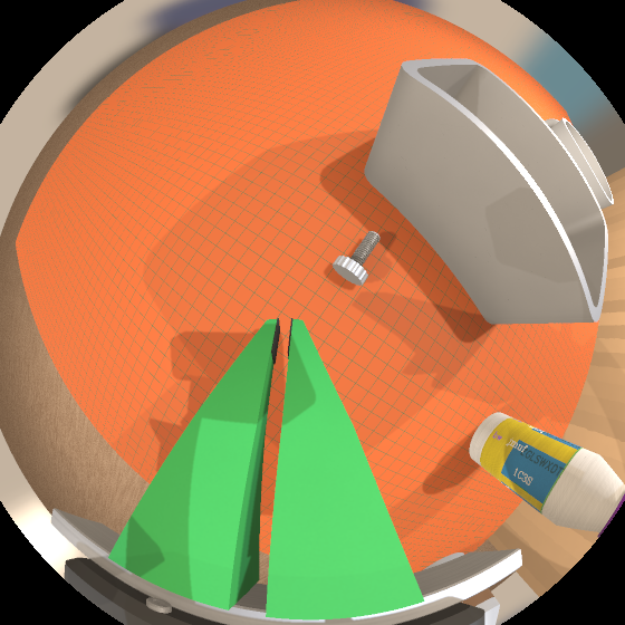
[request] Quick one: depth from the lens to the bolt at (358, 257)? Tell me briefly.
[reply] Roughly 11.5 centimetres.
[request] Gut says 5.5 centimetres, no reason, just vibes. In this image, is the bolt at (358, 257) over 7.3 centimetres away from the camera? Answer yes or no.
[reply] yes
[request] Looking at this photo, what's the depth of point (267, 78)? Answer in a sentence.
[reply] It's roughly 13.7 centimetres from the lens.
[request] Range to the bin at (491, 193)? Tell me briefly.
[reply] 6.5 centimetres from the camera.
